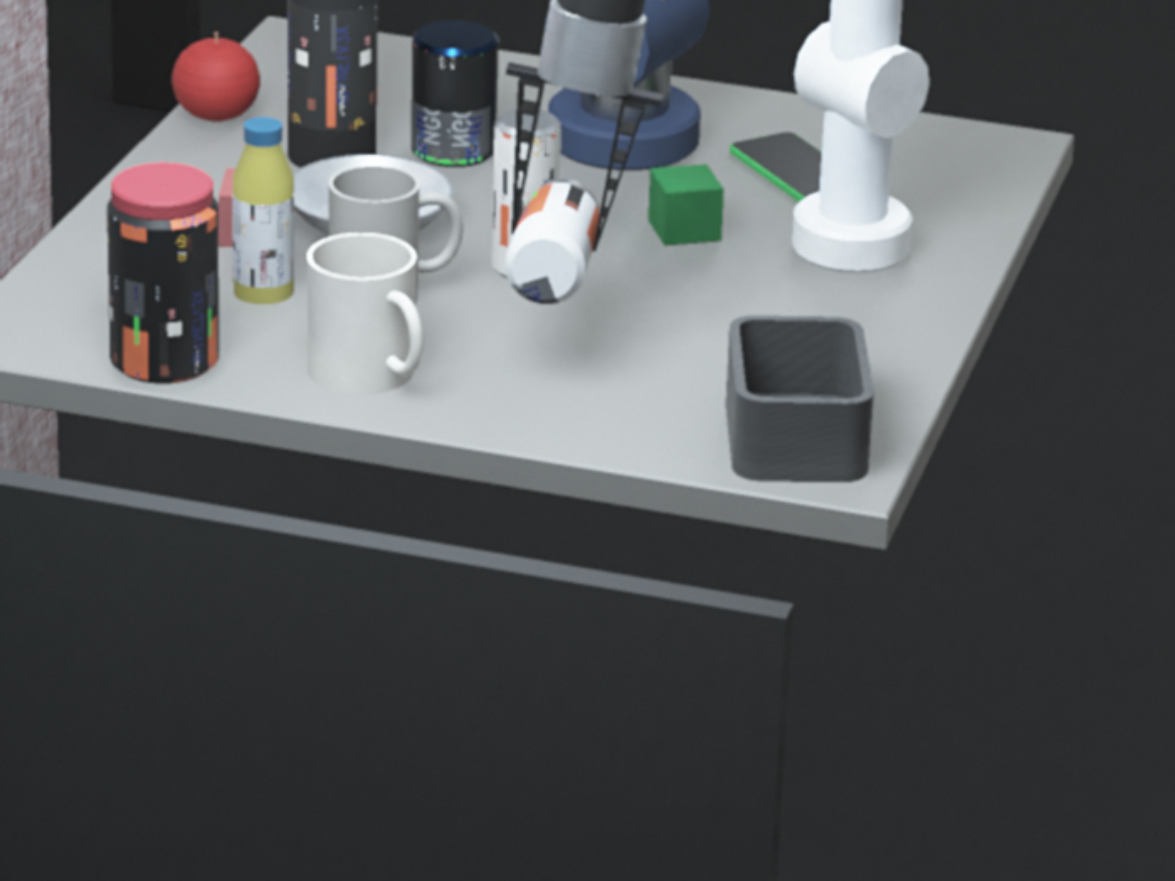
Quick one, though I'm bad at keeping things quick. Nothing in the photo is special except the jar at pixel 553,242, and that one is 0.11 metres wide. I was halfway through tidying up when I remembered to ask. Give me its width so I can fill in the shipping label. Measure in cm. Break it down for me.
Actual size ≈ 11.0 cm (given)
No estimate is needed, so the answer is 11.0 cm.
